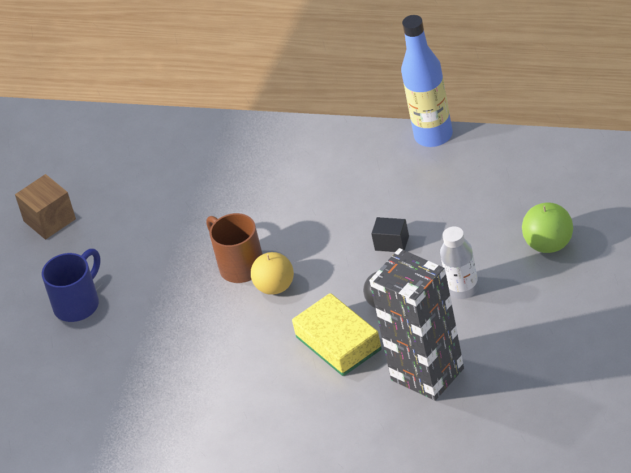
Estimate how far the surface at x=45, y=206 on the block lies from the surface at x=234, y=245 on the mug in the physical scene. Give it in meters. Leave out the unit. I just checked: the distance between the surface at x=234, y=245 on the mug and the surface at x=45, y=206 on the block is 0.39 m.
0.39
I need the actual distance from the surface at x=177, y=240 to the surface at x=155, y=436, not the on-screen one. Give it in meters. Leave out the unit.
0.46
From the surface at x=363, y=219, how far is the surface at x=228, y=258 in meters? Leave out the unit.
0.26
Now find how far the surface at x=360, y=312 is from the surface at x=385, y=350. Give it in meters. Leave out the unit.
0.19
